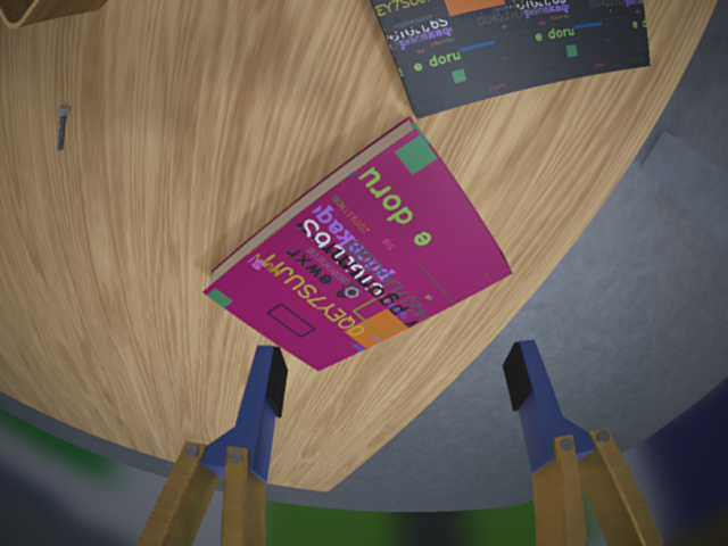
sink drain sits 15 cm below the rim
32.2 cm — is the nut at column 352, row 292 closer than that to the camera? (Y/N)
Y.
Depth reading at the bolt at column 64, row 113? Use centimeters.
The bolt at column 64, row 113 has a depth from the camera of 17.5 cm.
